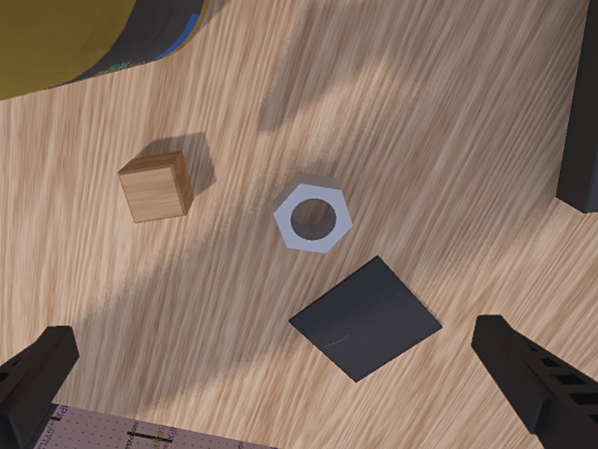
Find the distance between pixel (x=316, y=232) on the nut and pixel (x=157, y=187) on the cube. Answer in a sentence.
I'd say 0.076 m.
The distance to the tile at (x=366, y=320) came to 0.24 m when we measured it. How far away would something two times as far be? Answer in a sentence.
That would be 0.48 m.
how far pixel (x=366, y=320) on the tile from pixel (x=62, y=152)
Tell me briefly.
Straight line: 0.179 m.
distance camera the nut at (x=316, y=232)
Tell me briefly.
0.207 m.
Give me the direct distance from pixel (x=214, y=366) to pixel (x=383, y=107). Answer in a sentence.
It comes to 0.174 m.
